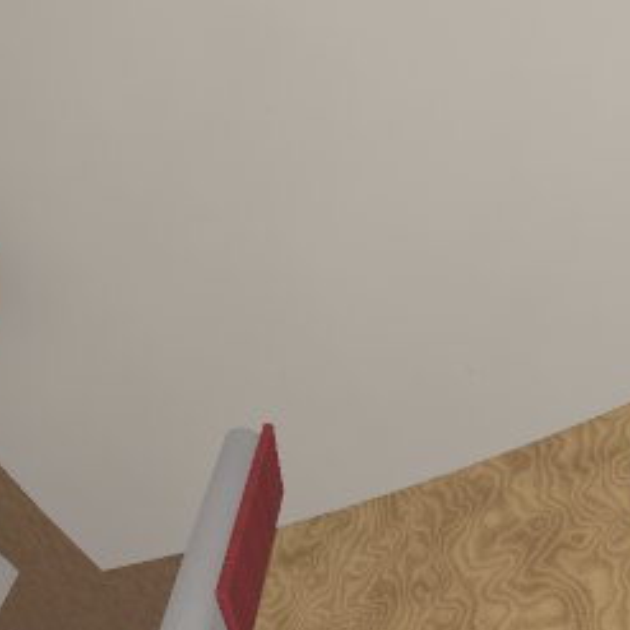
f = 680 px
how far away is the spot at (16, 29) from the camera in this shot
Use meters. 0.211
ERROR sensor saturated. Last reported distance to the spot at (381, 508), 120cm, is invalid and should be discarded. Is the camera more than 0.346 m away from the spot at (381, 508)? Yes.
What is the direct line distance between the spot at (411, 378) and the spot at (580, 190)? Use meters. 0.094
